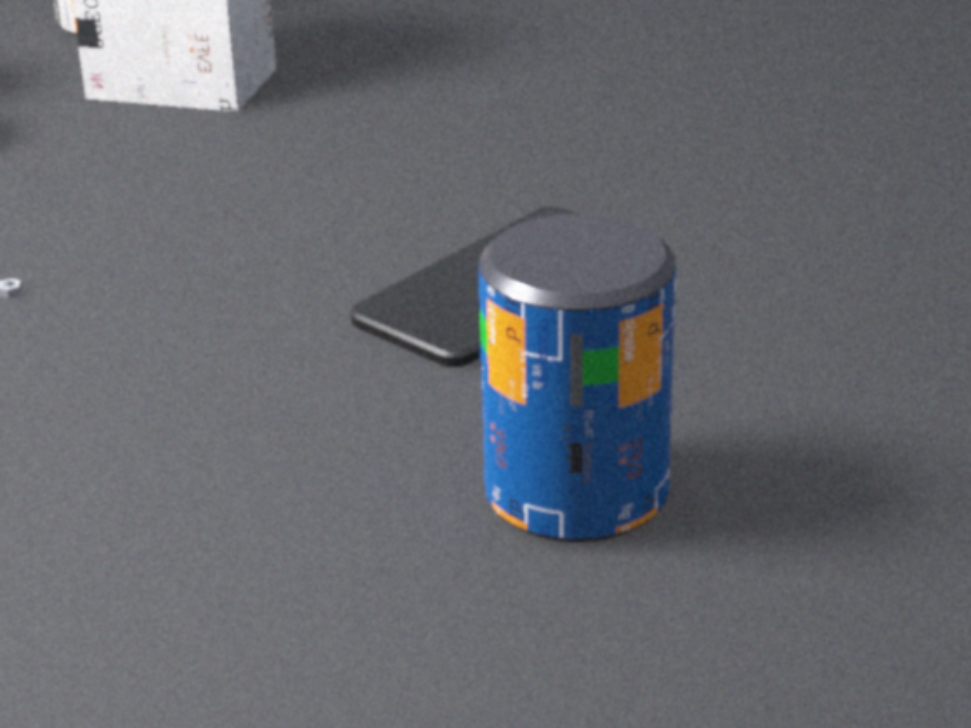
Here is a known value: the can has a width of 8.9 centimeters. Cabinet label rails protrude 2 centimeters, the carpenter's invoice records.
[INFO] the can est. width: 8.9 centimeters
